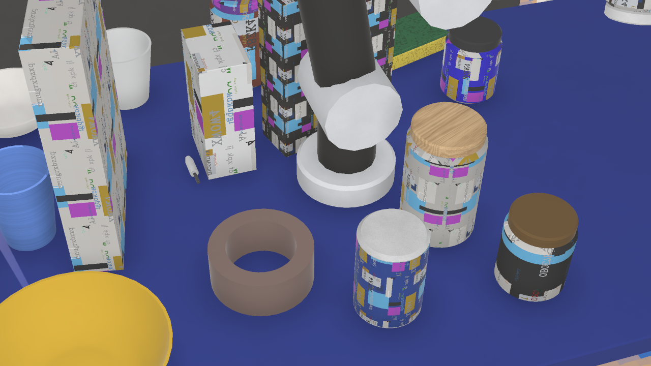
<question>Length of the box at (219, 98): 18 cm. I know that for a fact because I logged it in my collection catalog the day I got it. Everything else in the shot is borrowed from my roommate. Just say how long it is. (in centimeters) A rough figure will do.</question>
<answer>18 cm</answer>
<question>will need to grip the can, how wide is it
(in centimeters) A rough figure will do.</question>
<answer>approximately 7 cm</answer>
